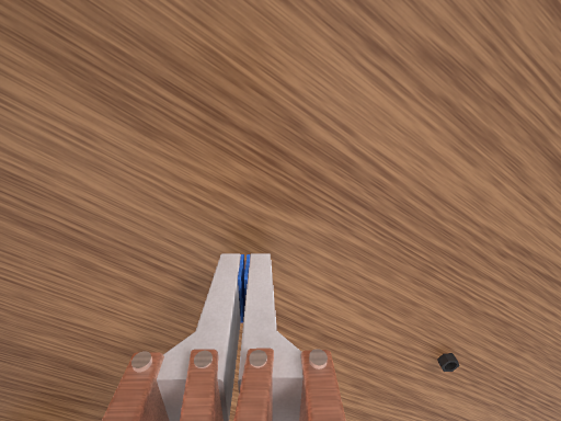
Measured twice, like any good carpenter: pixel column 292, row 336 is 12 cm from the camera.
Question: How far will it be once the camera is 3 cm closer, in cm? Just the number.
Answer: 9

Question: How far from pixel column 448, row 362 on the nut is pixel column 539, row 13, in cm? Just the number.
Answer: 12.8

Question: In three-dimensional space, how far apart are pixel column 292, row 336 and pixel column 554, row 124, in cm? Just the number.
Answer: 11.3

